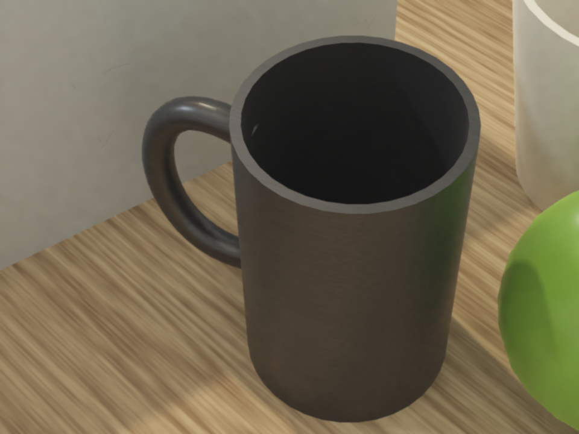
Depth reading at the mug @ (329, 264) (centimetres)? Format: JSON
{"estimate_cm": 28.8}
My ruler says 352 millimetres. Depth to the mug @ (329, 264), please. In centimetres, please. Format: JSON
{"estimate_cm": 35.2}
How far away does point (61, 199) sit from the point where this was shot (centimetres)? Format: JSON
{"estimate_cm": 46.9}
